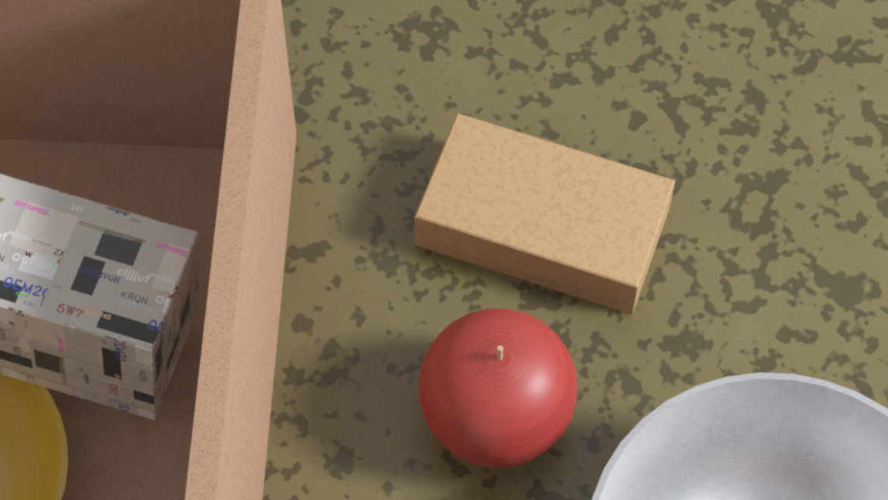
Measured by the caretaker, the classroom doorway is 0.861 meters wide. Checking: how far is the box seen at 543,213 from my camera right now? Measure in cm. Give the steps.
True span ≈ 6.8 cm
Opposite edges: (521, 278), (563, 146)
Apparent span = √((563 − 521)² + (278 − 146)²) = 139 px
Focal length ≈ 2120 px
Depth = focal length × true span ÷ apparent span = 2120 × 6.8 ÷ 139 = 103.7 cm
